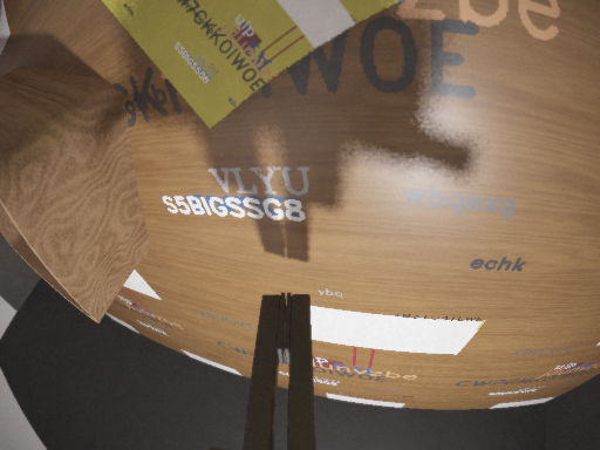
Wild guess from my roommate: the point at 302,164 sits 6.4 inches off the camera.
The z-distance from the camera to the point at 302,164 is 4.5 inches.
